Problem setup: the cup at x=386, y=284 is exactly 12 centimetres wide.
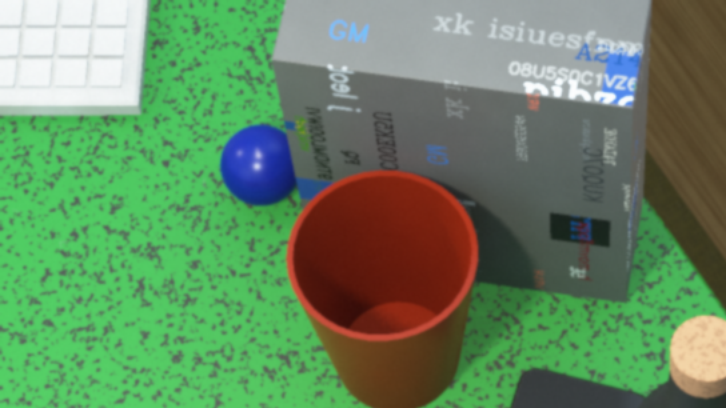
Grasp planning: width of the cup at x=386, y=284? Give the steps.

Physical size = 12.0 cm, as given
There's nothing to calculate: the width is 12.0 cm.
